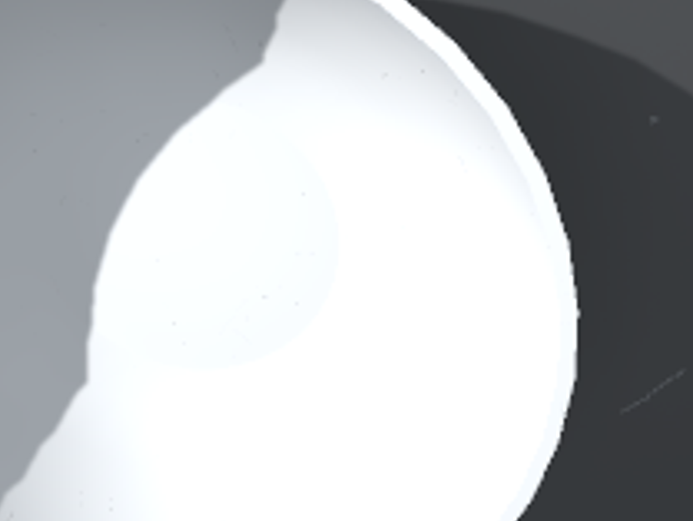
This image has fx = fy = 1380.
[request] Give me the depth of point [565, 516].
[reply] Roughly 29.7 cm
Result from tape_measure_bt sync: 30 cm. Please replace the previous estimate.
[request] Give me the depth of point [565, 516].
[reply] 30 cm
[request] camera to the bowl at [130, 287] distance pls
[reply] Roughly 28.2 cm
